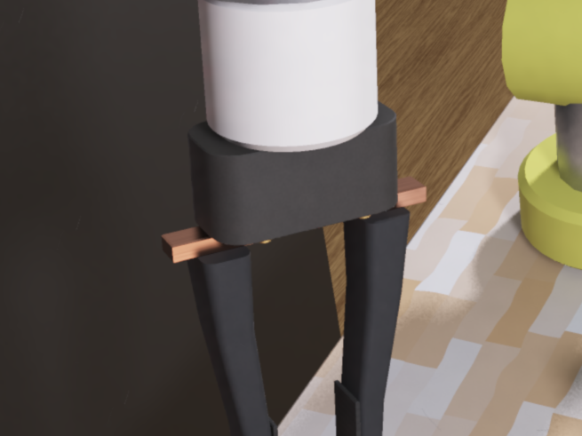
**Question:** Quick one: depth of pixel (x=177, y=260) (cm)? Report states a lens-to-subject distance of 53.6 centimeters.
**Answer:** 53.6 centimeters

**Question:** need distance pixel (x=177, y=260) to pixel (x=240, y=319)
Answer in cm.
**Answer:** 3.4 centimeters

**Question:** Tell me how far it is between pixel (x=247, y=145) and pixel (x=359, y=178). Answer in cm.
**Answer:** 4.7 centimeters

